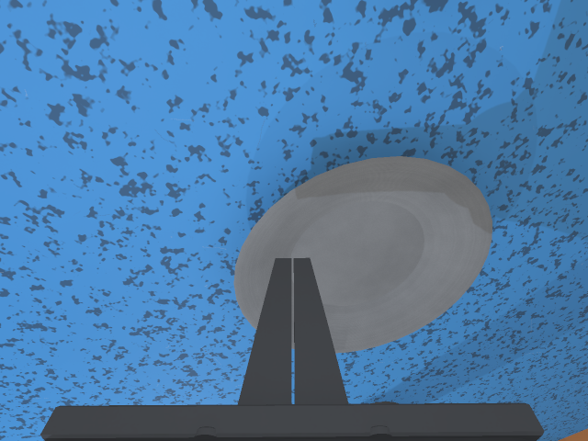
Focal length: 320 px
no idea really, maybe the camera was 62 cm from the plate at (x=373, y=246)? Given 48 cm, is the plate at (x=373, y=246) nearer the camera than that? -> Yes.
